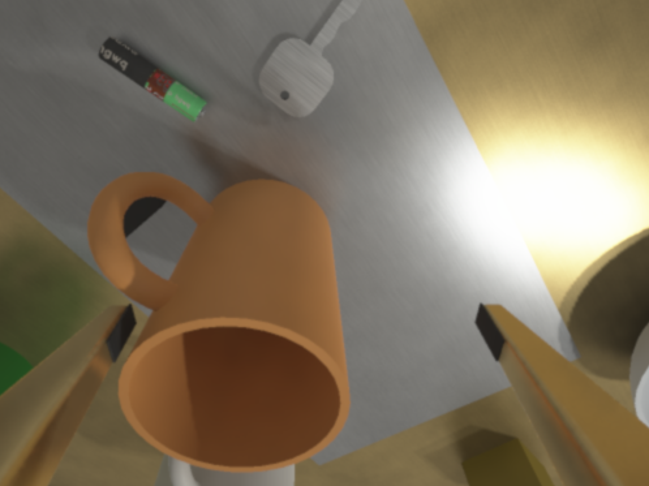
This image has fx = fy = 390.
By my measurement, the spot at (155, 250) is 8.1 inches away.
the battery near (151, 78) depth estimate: 6 inches
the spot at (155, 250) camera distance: 8.1 inches
